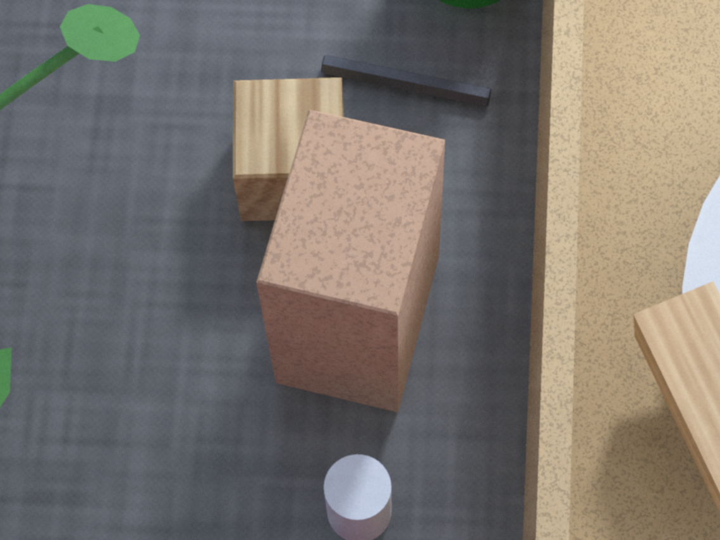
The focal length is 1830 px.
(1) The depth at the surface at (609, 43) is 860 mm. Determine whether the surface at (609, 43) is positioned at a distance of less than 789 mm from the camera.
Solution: No.
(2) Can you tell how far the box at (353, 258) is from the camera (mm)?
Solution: That's 695 mm.
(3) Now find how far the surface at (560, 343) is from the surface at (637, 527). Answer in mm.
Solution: Straight line: 108 mm.
